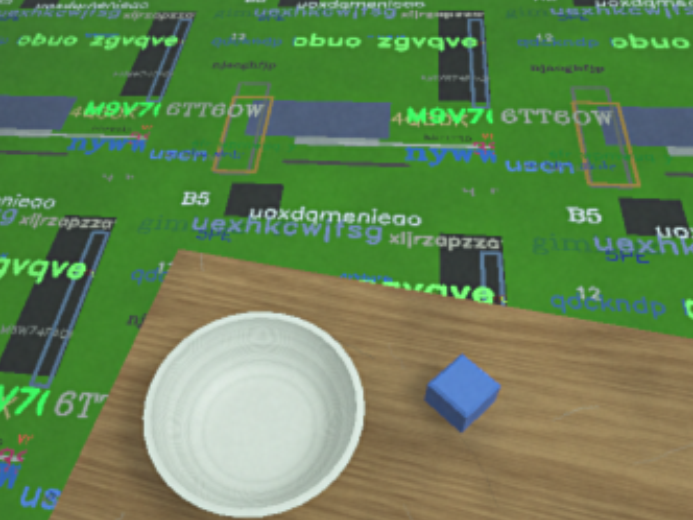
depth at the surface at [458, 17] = 19 inches
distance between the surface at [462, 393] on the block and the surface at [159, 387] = 5 inches
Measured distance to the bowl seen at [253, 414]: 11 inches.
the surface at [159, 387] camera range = 10 inches
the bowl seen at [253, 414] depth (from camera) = 11 inches
